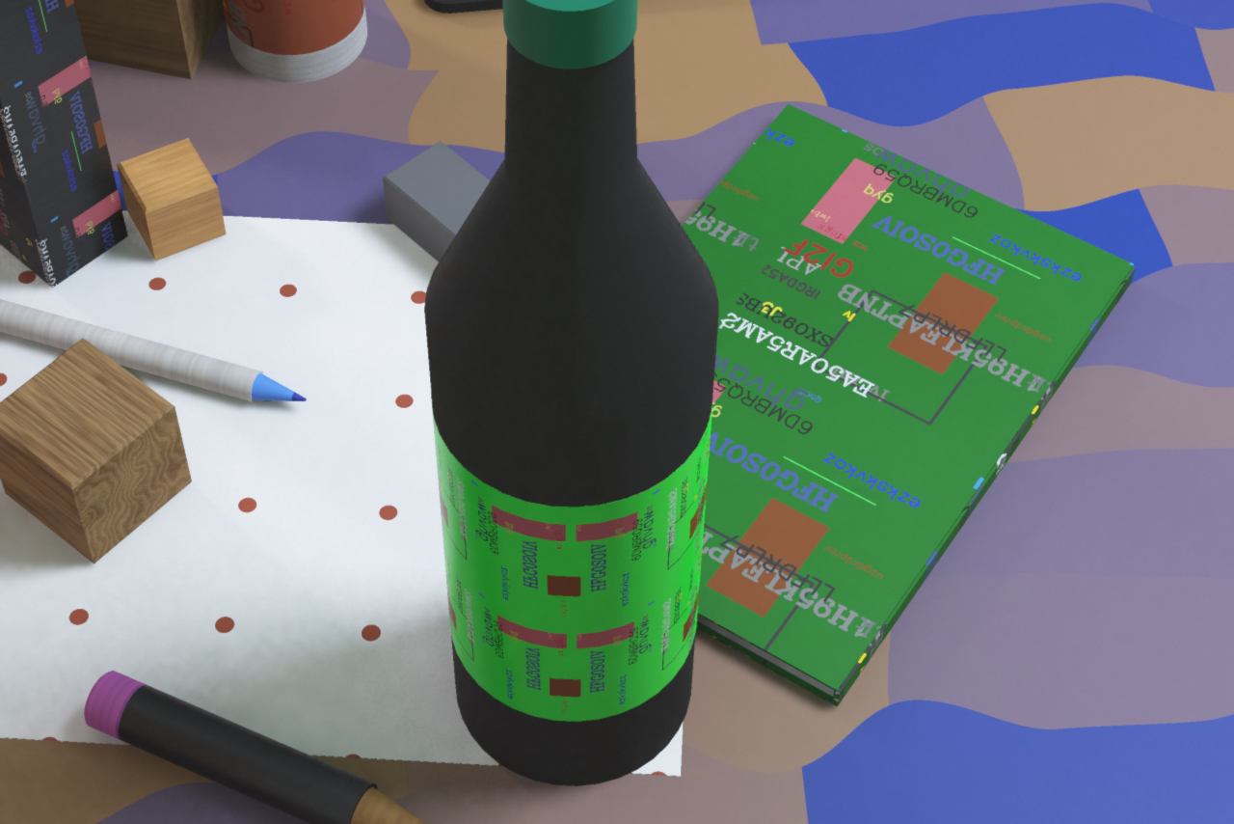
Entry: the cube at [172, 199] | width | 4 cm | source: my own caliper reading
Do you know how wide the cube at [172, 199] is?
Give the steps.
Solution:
True size ~ 4.0 cm, as given
No estimate is needed, so the answer is 4.0 cm.
